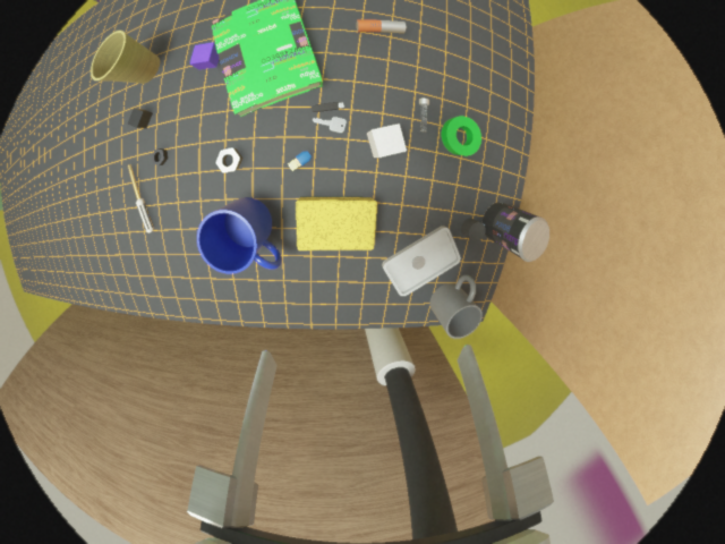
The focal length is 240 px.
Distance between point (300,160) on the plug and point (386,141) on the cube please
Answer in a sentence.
A straight line from point (300,160) on the plug to point (386,141) on the cube would be 120 mm long.
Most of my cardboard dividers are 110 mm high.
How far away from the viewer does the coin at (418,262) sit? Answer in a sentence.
The range from the camera to the coin at (418,262) is 406 mm.
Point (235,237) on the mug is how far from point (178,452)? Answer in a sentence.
Taking depth into account, point (235,237) on the mug and point (178,452) are 479 mm apart.
